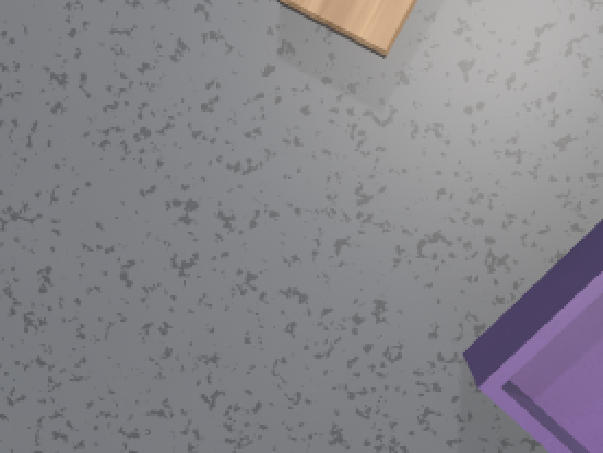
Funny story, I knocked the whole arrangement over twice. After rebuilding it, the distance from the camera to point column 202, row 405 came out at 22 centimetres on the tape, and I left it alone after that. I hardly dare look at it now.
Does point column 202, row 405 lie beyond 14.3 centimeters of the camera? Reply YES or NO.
YES
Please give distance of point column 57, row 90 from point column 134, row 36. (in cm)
2.3 centimeters
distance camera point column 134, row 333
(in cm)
21.8 centimeters
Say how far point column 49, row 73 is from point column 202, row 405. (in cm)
9 centimeters
